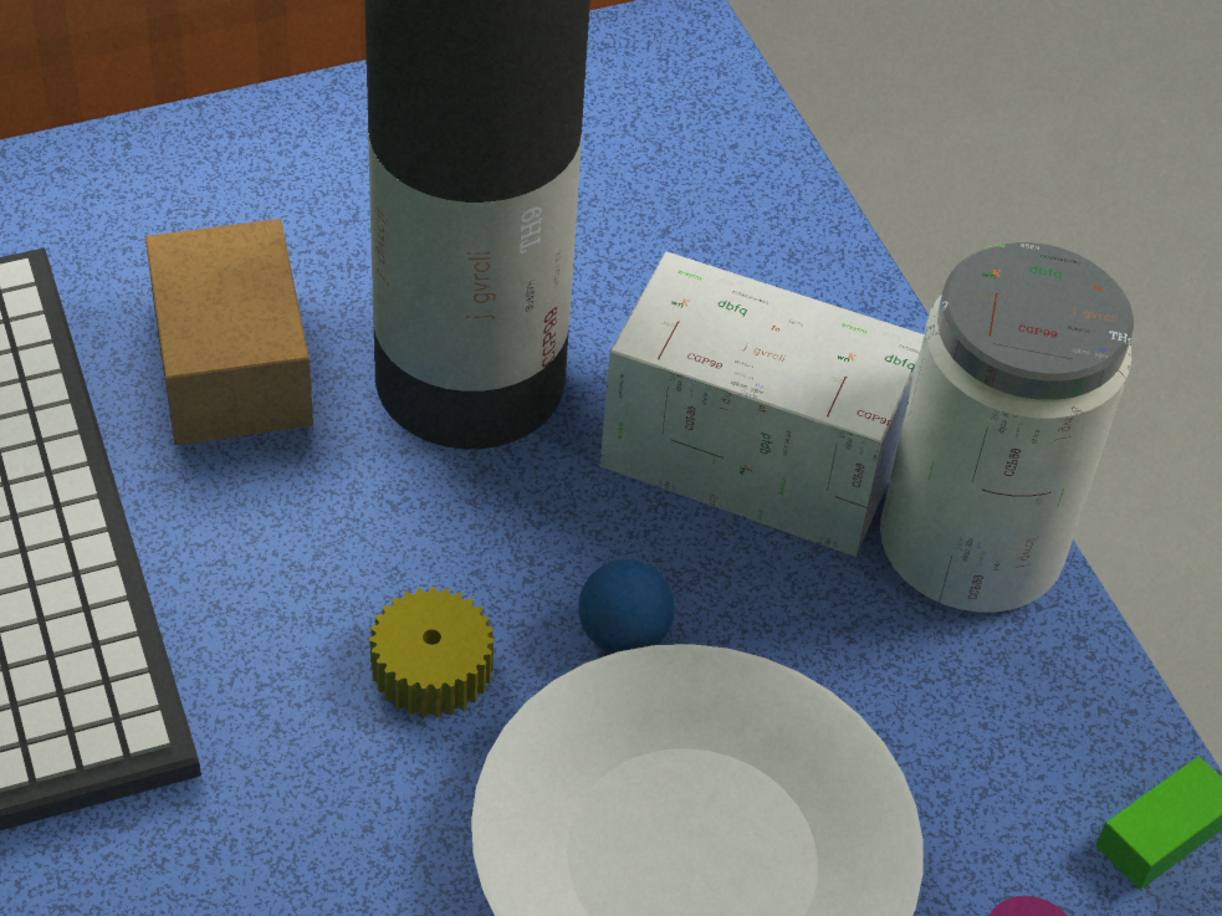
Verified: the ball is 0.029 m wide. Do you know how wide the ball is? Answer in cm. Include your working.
True size ≈ 2.9 cm, as given
There's nothing to calculate: the width is 2.9 cm.
